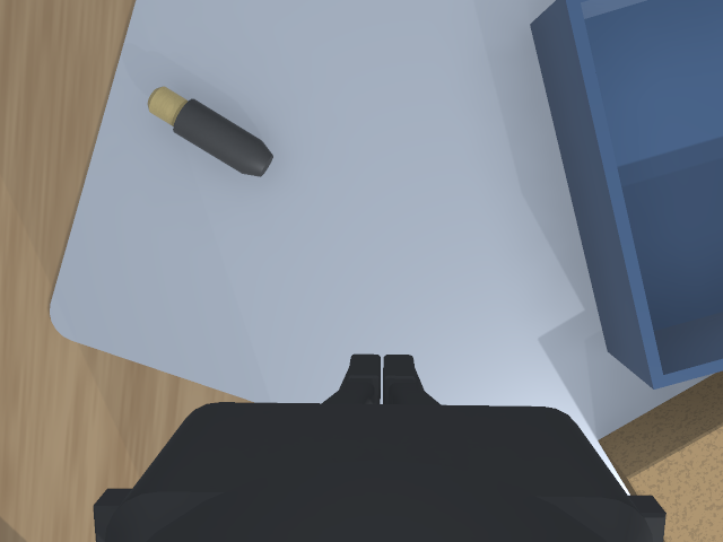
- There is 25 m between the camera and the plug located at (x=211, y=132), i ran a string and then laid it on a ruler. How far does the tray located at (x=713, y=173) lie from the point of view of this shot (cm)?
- Approximately 25.8 centimetres.
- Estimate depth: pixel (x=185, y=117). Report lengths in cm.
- Close to 24.8 centimetres.
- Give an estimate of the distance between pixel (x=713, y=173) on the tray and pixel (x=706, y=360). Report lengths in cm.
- Around 8.3 centimetres, point to point.
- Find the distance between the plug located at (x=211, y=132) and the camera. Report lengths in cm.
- It looks closer to 24.9 centimetres, so I'd double-check that 25 m.
